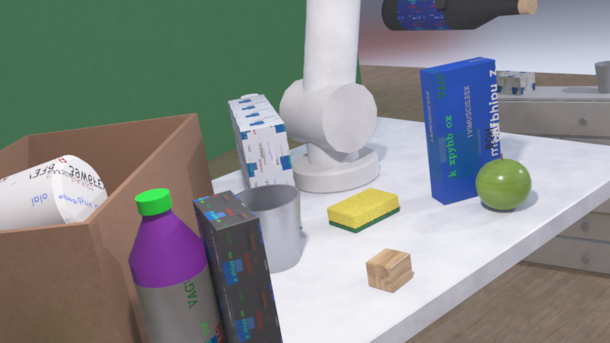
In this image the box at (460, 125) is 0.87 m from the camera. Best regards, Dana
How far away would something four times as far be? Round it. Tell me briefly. That would be 3.48 m.
